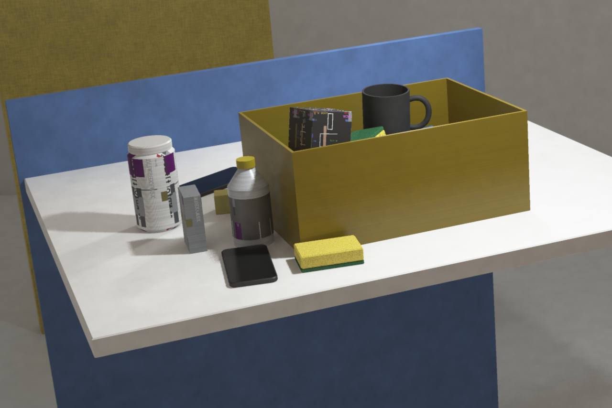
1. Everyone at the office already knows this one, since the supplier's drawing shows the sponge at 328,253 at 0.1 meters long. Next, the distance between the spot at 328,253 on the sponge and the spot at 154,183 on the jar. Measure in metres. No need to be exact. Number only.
0.4
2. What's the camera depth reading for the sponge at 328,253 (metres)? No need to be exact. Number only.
1.8
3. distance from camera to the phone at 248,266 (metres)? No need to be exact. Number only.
1.8
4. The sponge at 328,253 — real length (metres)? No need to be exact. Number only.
0.1
